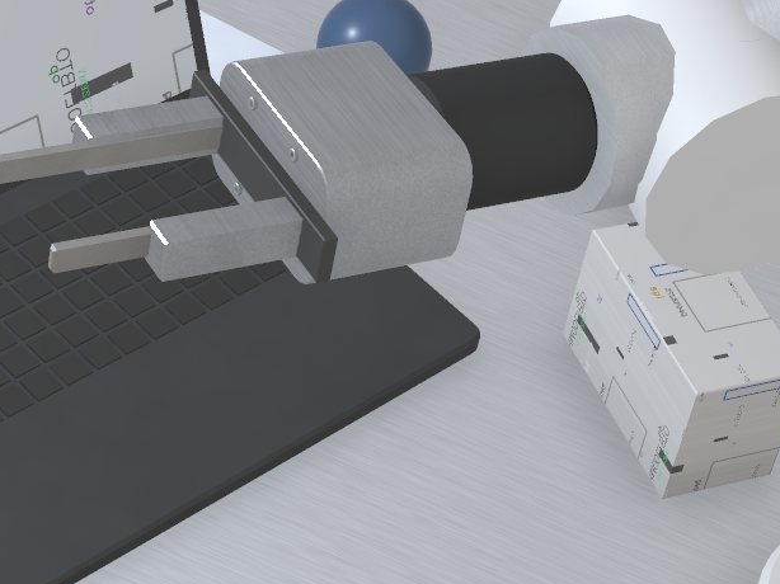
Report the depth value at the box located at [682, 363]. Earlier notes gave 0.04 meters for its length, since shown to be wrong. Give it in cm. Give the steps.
Actual size ≈ 15.0 cm
Opposite edges: (609, 227), (759, 476)
Size in the image = √((759 − 609)² + (476 − 227)²) = 291 px
Focal length ≈ 2910 px
Depth = focal length × actual size / size in the image = 2910 × 15.0 / 291 = 150.0 cm
